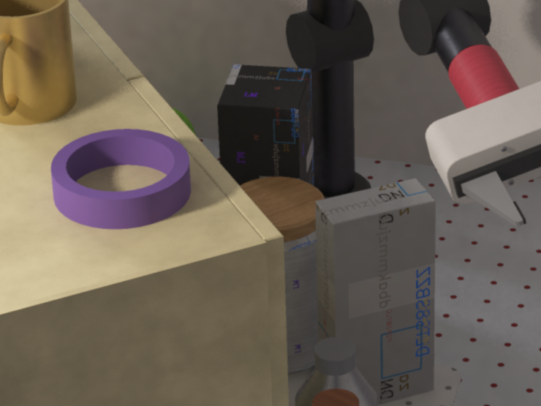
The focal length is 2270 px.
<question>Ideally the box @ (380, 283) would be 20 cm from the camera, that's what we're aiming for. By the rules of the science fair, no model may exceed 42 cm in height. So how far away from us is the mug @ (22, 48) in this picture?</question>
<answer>166 cm</answer>
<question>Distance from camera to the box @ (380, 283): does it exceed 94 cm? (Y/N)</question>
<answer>Y</answer>
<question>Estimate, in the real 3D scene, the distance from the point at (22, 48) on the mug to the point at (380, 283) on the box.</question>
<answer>34 cm</answer>
